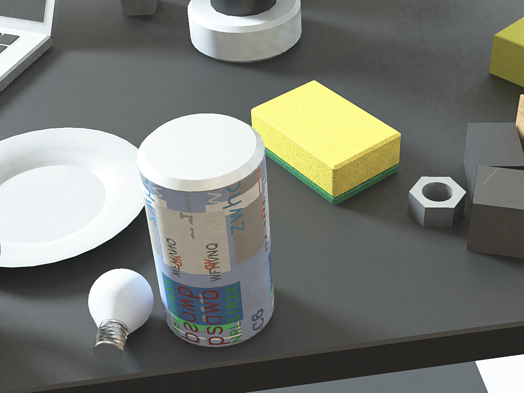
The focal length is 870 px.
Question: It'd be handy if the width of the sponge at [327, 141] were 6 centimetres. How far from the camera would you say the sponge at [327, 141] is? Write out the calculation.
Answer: Real span ≈ 6.8 cm
Edge pixels: (297, 177), (351, 103)
Apparent span = √((351 - 297)² + (177 - 103)²) = 92 px
Distance = focal length × real span / apparent span = 870 × 6.8 / 92 = 64.3 cm
